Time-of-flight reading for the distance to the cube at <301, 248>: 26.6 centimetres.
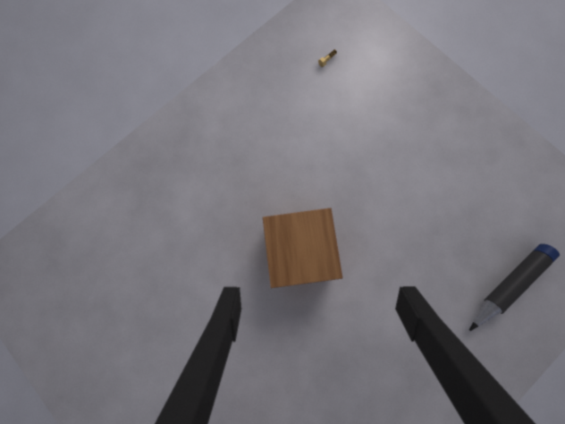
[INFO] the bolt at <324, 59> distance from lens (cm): 36.4
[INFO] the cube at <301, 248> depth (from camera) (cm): 26.6
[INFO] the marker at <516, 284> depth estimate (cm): 30.1
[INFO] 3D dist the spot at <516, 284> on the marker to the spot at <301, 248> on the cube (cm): 24.2
